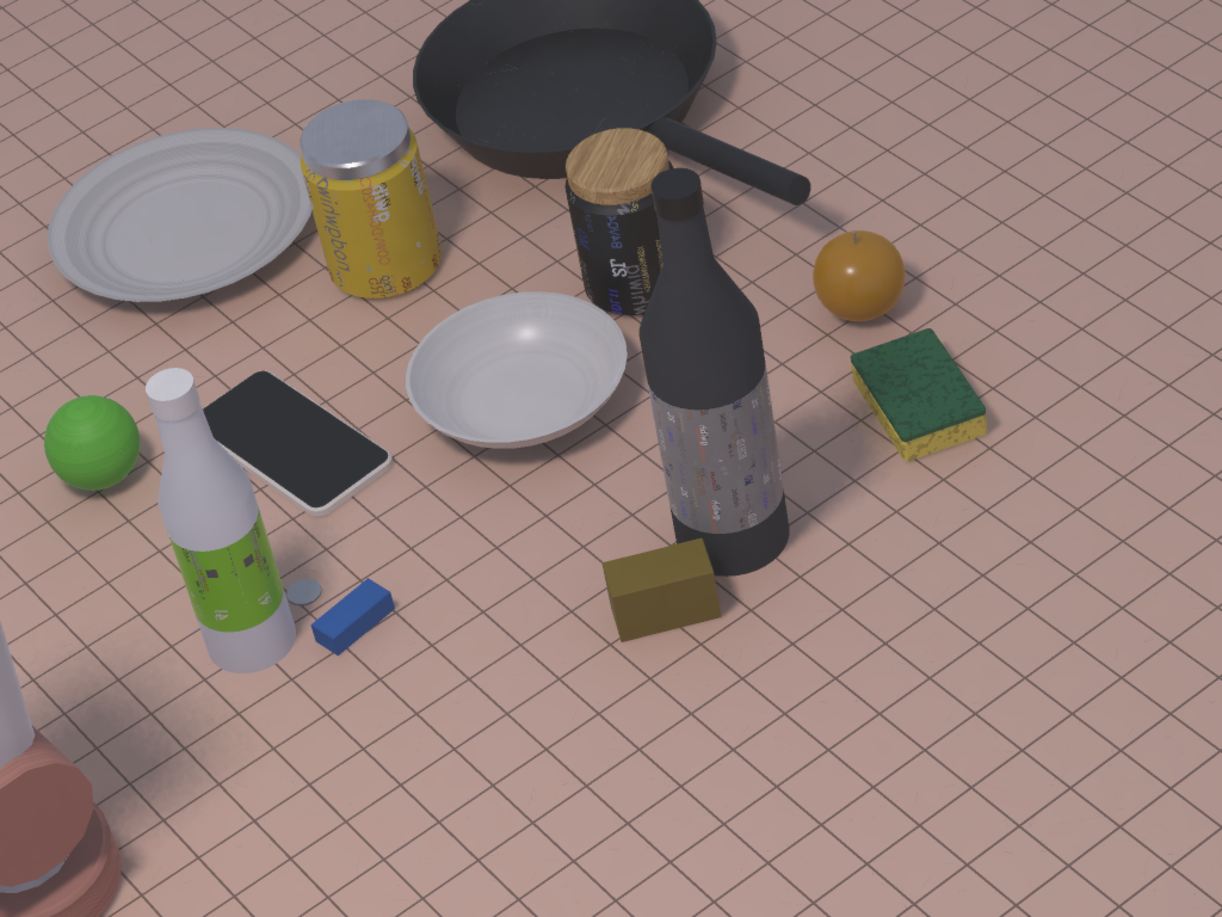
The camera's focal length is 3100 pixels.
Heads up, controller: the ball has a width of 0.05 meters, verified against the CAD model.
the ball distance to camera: 1.65 meters
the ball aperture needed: 0.05 meters
